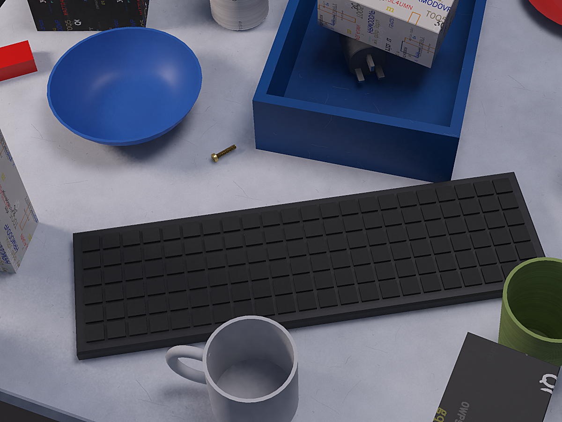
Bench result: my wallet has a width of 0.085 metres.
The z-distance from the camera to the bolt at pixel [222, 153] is 0.959 metres.
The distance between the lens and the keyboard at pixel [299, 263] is 0.87 metres.
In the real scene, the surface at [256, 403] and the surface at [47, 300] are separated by 0.253 metres, point to point.
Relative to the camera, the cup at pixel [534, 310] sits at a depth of 0.82 metres.
